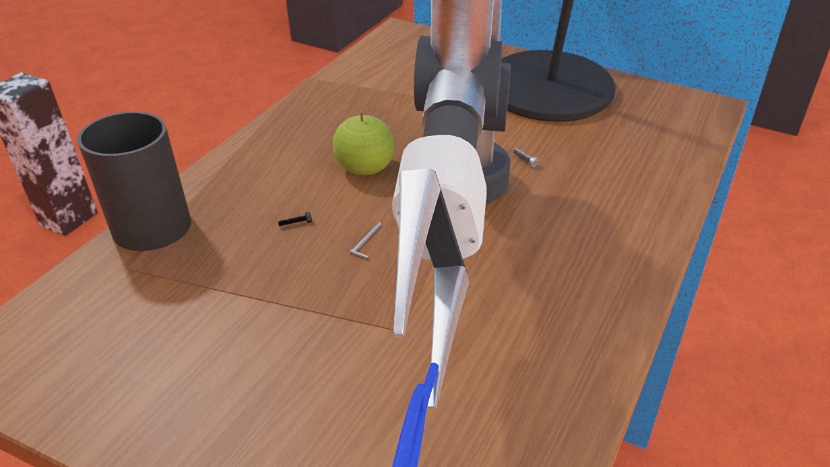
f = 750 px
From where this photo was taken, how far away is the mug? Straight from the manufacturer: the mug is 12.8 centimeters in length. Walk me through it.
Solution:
Real span = 12.8 cm (from the question)
Edges: (114, 113), (159, 247)
Apparent span = sqrt((159 - 114)**2 + (247 - 113)**2) = 141 px
Distance from the camera = focal length * real span / apparent span = 750 * 12.8 / 141 = 68.1 cm
